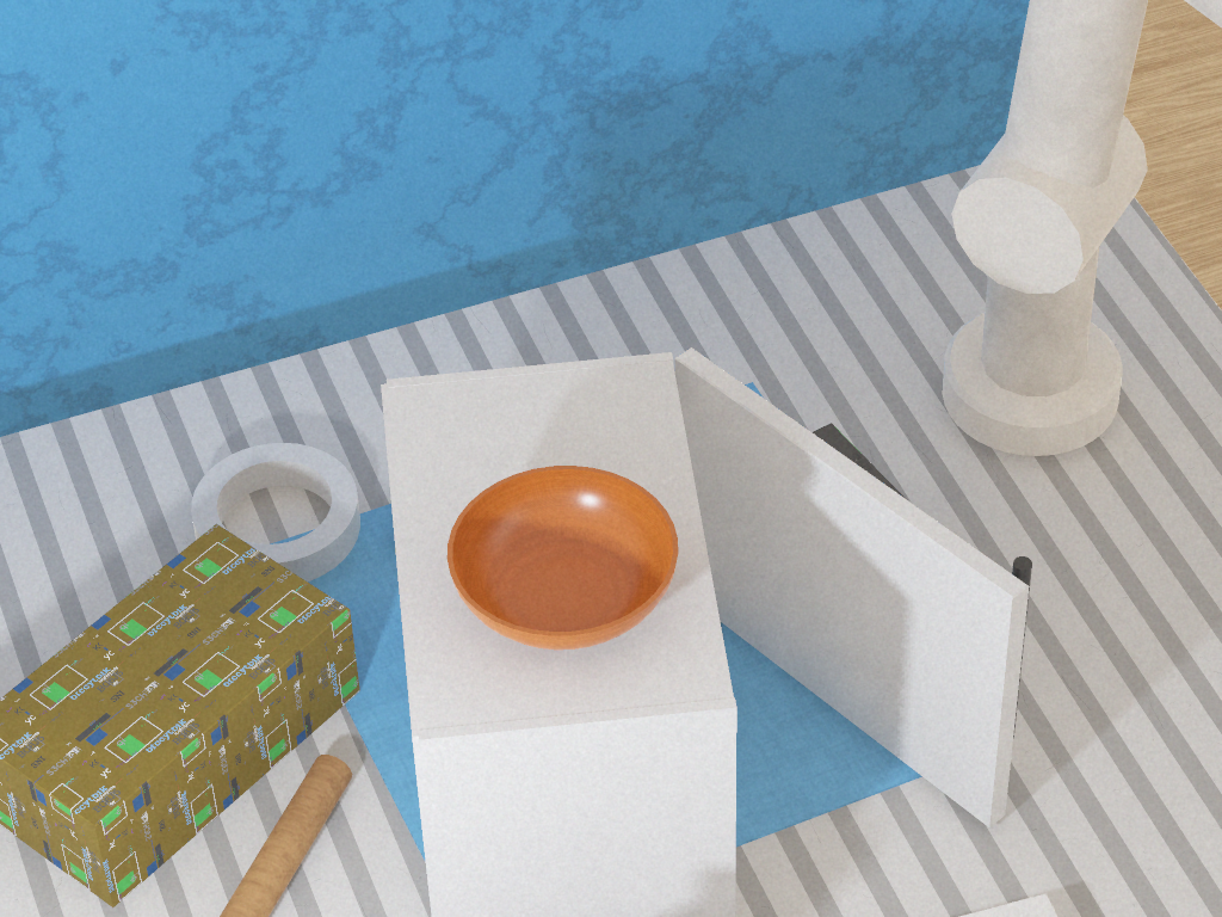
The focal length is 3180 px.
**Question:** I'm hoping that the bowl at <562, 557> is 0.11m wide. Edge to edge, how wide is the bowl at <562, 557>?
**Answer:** Approximately 0.13m

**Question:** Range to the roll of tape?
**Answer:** Approximately 2.13m

